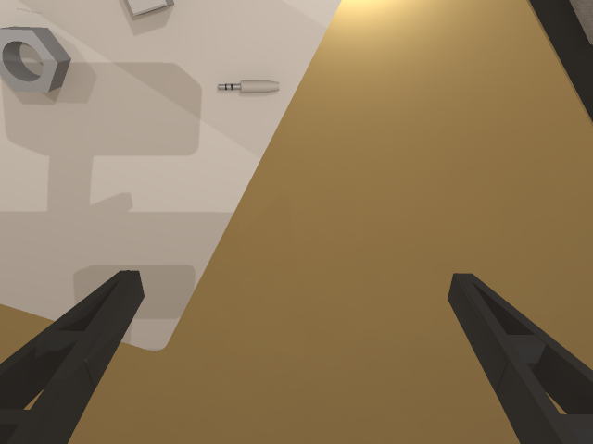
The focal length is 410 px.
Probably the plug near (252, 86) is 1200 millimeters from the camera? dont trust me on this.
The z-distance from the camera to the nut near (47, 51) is 219 millimeters.
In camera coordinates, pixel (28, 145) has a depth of 262 millimeters.
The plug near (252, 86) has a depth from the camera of 241 millimeters.
